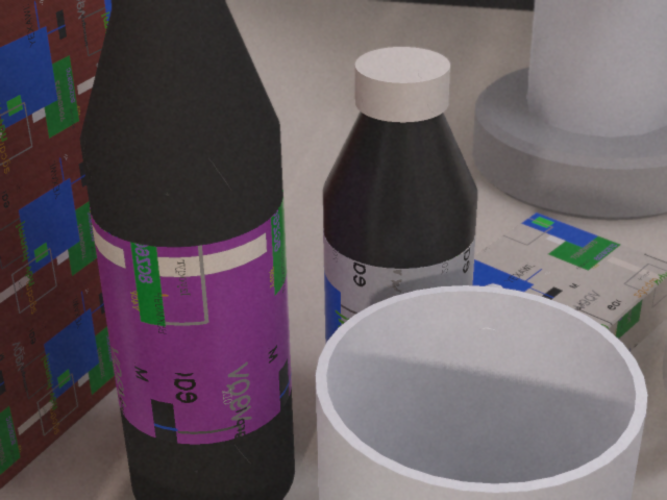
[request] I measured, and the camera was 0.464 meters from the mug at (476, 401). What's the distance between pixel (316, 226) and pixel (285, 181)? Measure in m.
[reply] 0.066 meters.
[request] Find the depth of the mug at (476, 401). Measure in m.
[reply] 0.464 meters.
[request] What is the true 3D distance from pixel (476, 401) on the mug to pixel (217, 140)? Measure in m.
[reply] 0.161 meters.
